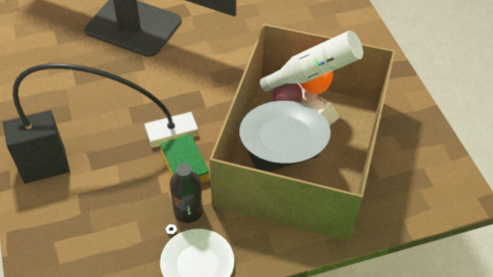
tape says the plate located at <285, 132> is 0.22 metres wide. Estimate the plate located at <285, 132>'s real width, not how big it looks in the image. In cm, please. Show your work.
Physical size = 22.0 cm, as given
There's nothing to calculate: the width is 22.0 cm.
